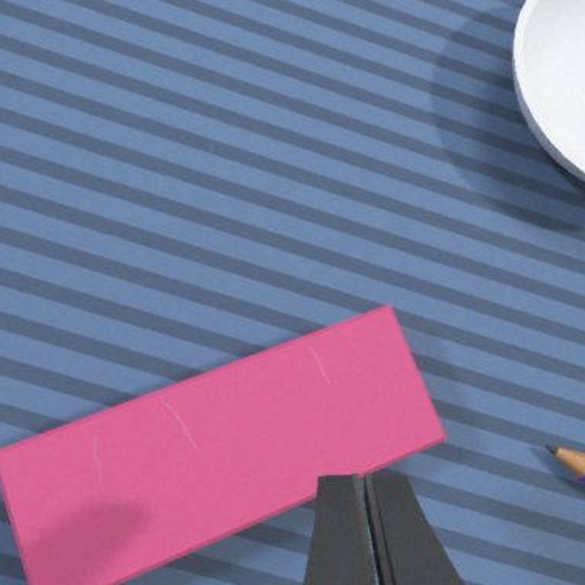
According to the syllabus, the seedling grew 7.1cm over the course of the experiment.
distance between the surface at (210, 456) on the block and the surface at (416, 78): 14.9cm
